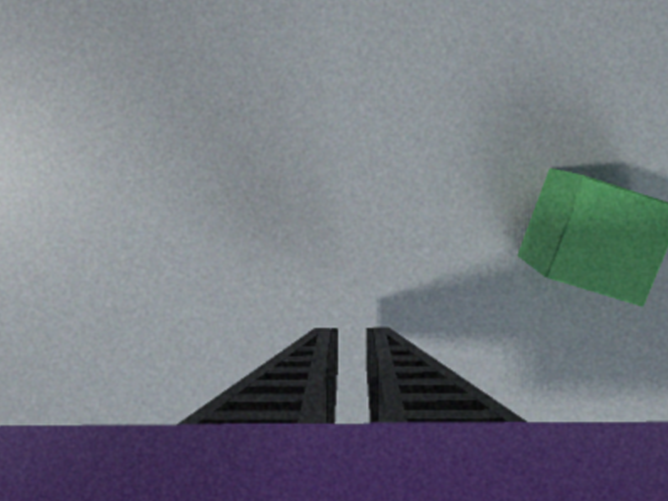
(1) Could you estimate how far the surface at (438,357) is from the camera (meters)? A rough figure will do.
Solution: 0.19 m
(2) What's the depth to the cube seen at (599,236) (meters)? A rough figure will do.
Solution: 0.15 m
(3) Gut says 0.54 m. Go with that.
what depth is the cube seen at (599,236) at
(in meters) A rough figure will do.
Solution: 0.15 m
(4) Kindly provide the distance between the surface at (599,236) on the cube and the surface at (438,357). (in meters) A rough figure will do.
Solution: 0.06 m
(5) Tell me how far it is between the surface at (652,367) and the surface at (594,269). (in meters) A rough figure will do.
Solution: 0.06 m
